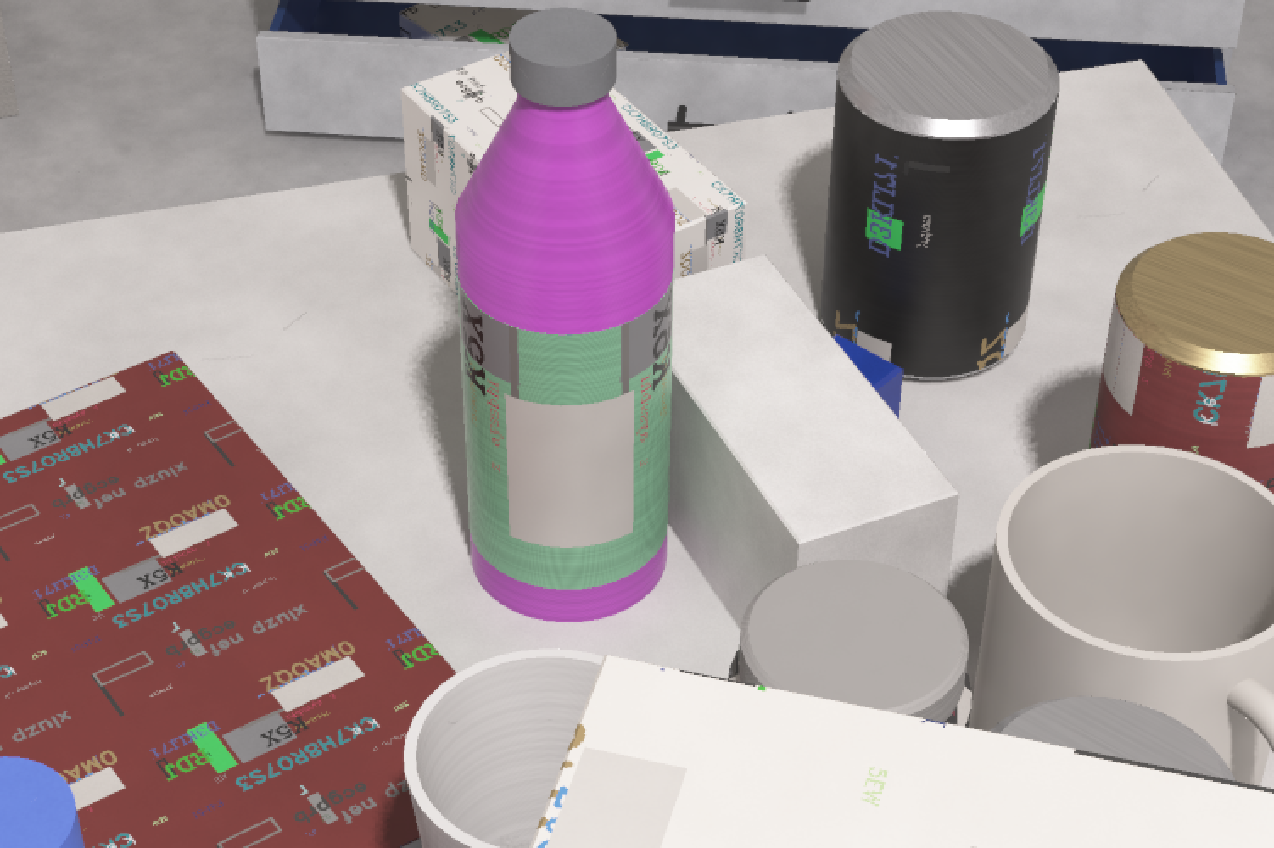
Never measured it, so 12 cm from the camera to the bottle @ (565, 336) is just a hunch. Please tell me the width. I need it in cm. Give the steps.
Distance ≈ 77.9 cm
Edge pixels: (460, 315), (672, 315)
Apparent size = 672 − 460 = 212 px
Focal length ≈ 2630 px
Real size = distance × apparent size / focal length = 77.9 × 212 / 2630 = 6.3 cm
